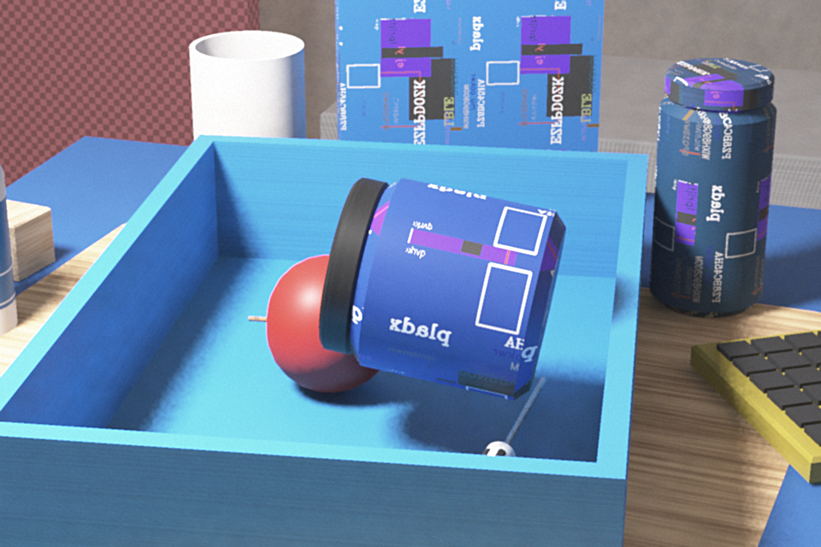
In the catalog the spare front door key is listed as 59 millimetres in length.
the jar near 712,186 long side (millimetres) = 141
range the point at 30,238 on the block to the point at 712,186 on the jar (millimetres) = 390
